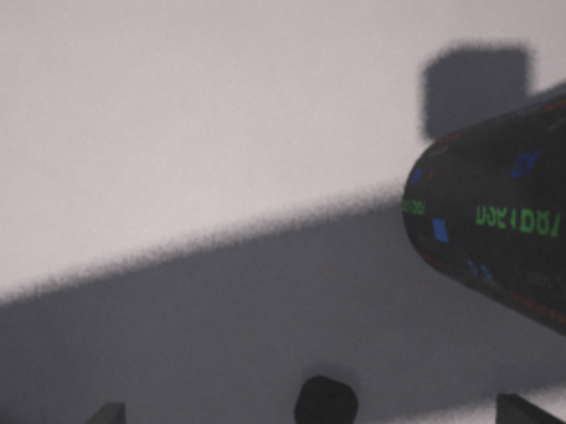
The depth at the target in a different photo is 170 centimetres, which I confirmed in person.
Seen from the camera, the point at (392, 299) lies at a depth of 19.1 centimetres.
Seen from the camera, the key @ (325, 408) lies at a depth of 18.9 centimetres.
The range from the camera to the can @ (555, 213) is 8.4 centimetres.
